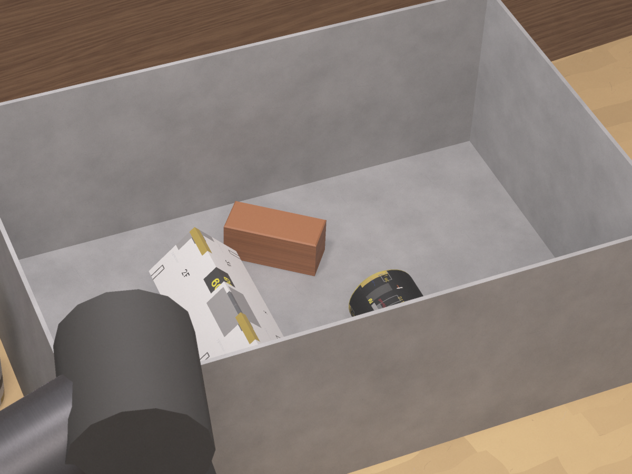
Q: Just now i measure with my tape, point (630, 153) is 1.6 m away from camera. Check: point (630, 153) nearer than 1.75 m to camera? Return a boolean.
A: true
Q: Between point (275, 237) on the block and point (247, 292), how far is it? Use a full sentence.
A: As the crow flies, point (275, 237) on the block to point (247, 292) is 0.08 m.
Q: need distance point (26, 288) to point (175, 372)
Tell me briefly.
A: Straight-line distance, point (26, 288) to point (175, 372): 0.26 m.
